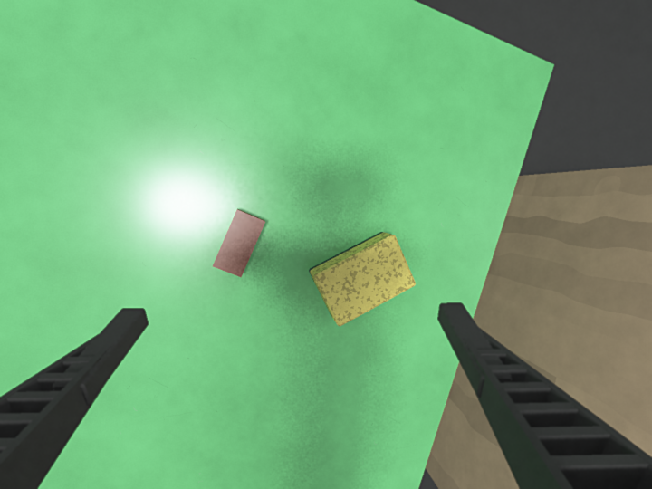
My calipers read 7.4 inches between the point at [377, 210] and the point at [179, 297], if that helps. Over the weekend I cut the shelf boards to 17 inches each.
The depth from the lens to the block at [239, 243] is 11.6 inches.
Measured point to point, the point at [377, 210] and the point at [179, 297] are 7.4 inches apart.
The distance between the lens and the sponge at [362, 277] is 12 inches.
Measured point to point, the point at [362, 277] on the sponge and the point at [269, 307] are 3.5 inches apart.
